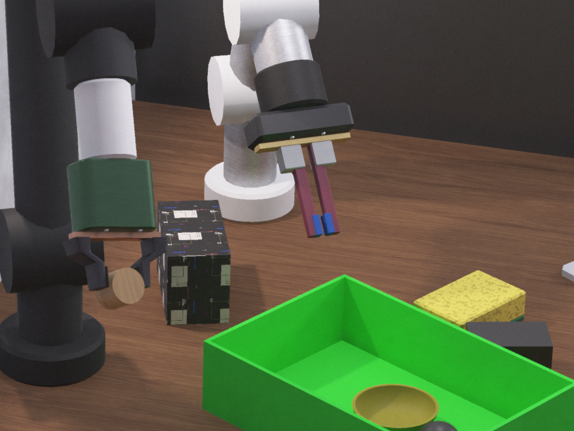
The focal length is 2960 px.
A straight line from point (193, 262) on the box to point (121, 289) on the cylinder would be 0.4 metres long.
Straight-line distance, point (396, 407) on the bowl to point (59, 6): 0.6 metres.
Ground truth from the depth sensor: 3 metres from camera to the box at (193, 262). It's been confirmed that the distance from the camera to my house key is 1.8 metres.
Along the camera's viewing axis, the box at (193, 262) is 3 metres out.
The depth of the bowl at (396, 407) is 2.9 metres.
